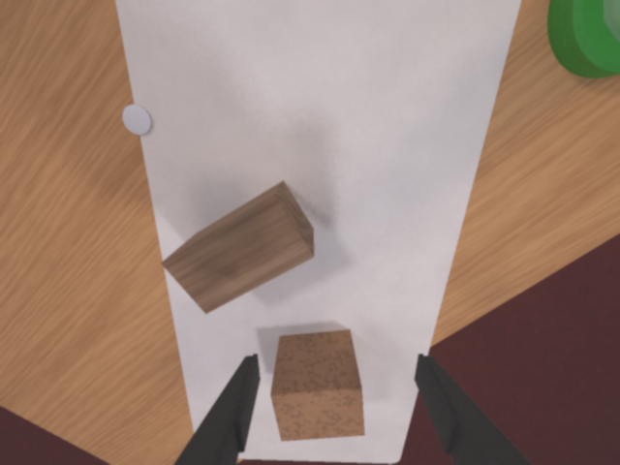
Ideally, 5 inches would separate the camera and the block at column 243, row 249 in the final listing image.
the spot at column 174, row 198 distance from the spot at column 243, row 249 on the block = 4 inches.
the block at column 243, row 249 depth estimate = 6 inches.
